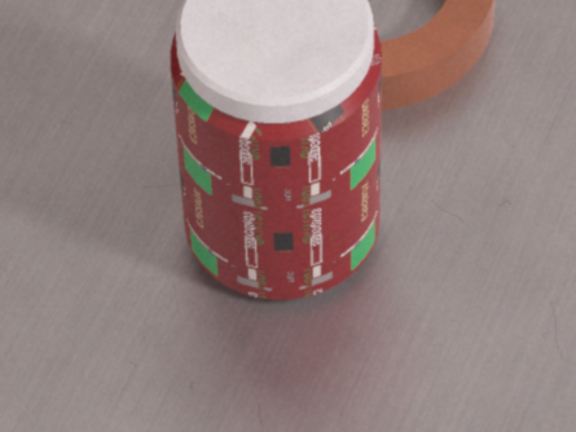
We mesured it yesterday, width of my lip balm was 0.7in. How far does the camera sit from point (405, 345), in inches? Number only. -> 45.8
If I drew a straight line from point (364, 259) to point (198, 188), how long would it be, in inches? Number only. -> 3.5
